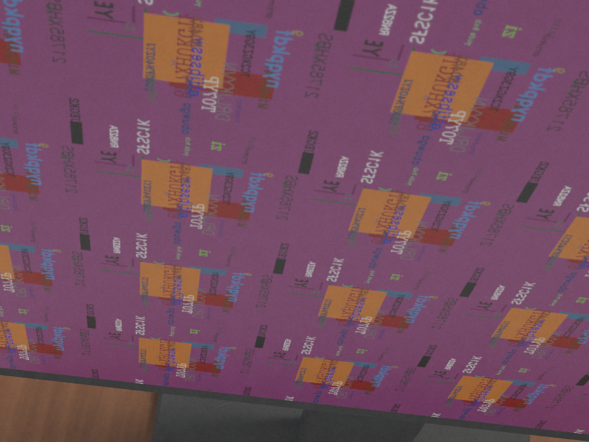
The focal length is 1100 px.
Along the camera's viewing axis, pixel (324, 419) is 56.1 cm out.
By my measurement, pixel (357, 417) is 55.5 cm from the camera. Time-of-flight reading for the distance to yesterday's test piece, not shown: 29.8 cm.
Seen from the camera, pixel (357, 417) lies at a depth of 55.5 cm.
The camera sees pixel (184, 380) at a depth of 50 cm.
